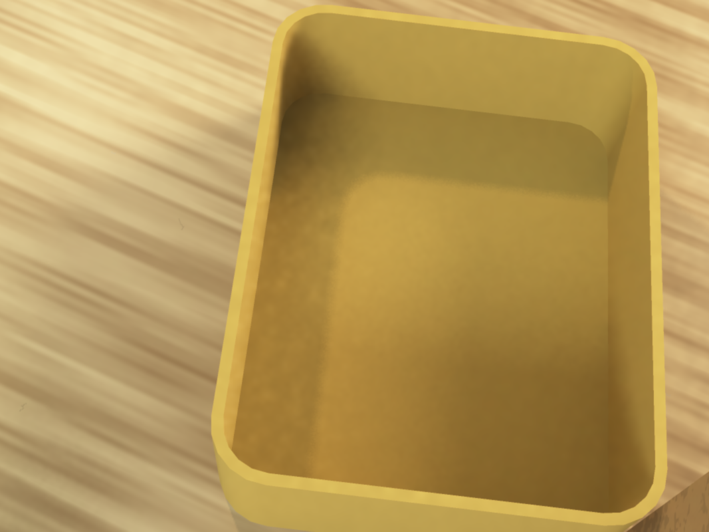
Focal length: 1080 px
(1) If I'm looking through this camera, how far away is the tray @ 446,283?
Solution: 26.5 centimetres
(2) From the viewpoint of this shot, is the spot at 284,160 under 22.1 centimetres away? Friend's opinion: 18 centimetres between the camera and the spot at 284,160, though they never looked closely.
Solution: no
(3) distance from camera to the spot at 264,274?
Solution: 26.3 centimetres
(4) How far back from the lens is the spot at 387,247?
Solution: 26.8 centimetres
